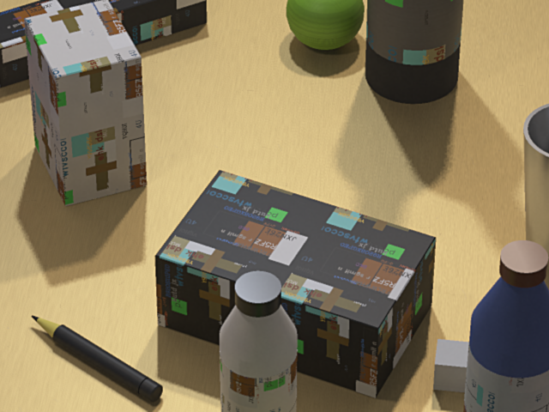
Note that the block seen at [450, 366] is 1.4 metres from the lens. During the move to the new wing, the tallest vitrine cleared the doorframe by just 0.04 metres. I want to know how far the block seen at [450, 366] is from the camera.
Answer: 1.4 metres.
